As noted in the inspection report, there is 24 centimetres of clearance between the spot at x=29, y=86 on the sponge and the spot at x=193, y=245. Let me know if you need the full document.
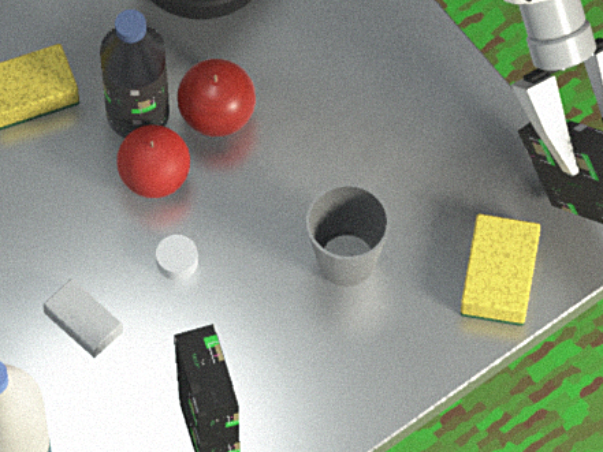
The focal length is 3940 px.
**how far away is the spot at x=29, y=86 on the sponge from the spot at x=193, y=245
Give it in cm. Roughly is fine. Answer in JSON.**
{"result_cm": 24}

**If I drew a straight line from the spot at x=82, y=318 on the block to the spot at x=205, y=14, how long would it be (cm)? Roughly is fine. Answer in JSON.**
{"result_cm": 37}

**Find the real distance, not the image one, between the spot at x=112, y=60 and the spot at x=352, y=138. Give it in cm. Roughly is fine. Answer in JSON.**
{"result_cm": 28}

